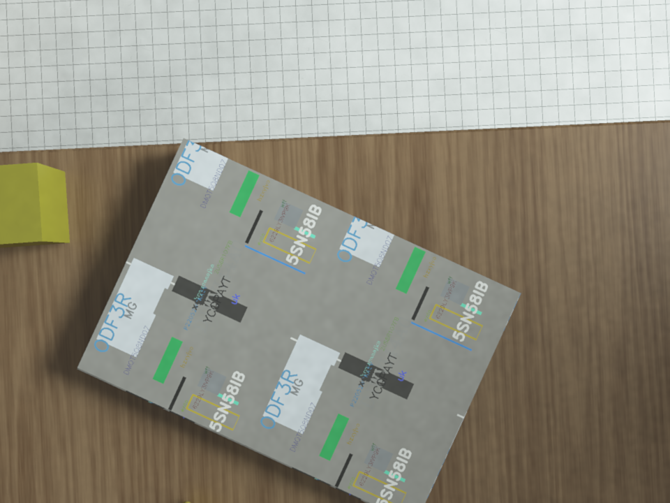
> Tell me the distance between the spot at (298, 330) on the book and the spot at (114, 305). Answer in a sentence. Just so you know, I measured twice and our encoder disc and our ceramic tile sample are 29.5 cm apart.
From the spot at (298, 330) on the book to the spot at (114, 305) it is 10.2 cm.
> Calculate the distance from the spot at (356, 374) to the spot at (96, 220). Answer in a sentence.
The spot at (356, 374) and the spot at (96, 220) are 17.6 cm apart.
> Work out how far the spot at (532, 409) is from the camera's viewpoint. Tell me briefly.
The depth at the spot at (532, 409) is 44.5 cm.
